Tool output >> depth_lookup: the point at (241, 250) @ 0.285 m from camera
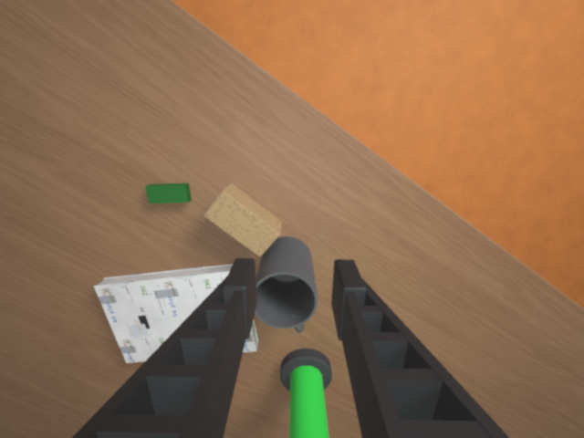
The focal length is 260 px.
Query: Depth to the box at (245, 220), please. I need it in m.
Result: 0.237
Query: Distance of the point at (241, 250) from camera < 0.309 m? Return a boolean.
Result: true
